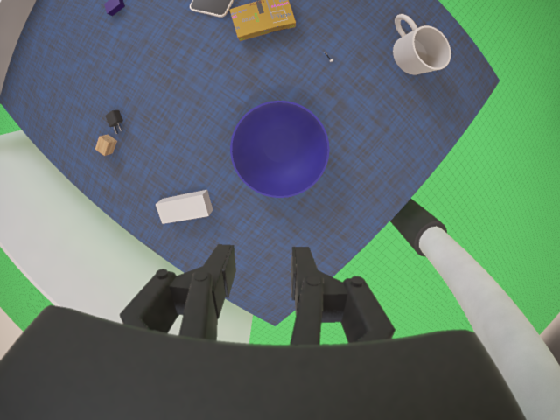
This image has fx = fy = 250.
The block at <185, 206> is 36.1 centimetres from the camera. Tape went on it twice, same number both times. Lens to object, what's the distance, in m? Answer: The camera is 0.361 meters from the block at <185, 206>.
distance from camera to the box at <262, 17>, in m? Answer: 0.263 meters from the camera.
